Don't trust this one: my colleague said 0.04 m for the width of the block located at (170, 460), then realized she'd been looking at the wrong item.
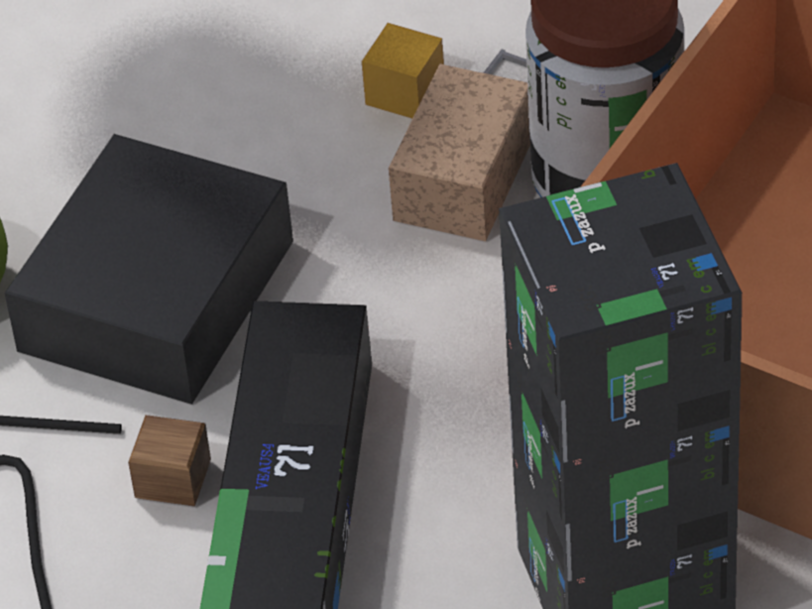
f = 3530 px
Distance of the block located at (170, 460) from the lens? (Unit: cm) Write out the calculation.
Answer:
Physical size ≈ 3.2 cm
Edge pixels: (131, 455), (208, 465)
Size in pixels = √((208 − 131)² + (465 − 455)²) = 78 px
Distance = focal length × physical size ÷ size in pixels = 3530 × 3.2 ÷ 78 = 144.8 cm
